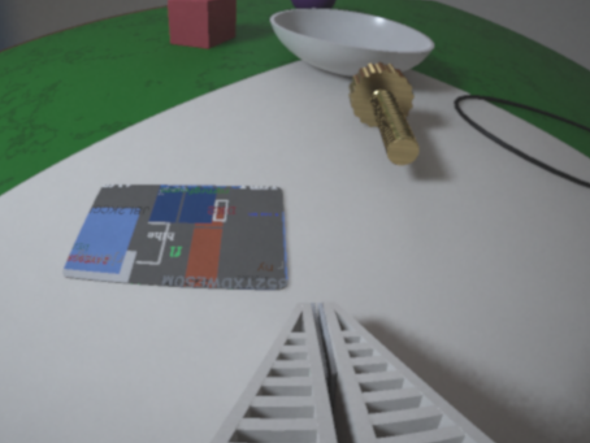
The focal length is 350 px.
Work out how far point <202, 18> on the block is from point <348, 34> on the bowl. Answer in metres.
around 0.146 m
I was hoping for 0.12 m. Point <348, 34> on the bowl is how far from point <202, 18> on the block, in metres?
around 0.146 m
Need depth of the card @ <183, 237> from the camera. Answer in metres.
around 0.128 m
